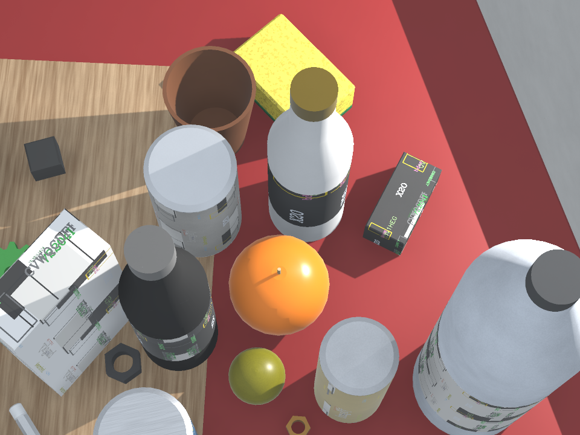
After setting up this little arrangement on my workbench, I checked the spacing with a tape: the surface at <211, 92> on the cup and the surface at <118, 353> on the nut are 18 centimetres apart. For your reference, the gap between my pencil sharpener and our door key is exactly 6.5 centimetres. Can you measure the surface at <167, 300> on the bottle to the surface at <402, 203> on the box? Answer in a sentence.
I get 20.1 centimetres.
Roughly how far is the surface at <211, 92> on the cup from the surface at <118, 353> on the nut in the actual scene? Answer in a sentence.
The answer is 18 centimetres.
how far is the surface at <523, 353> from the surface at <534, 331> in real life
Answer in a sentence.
I get 1.6 centimetres.
